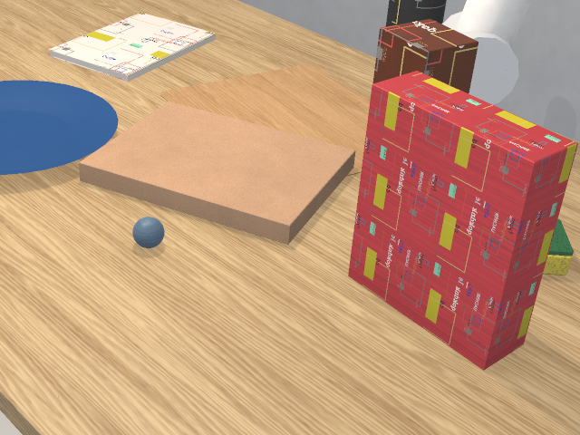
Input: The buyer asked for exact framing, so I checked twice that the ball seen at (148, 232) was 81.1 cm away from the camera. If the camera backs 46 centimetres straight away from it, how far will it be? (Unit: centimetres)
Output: 127.1 centimetres.
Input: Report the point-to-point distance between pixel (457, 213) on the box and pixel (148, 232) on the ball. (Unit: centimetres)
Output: 29.4 centimetres.
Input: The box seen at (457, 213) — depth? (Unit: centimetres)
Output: 68.1 centimetres.
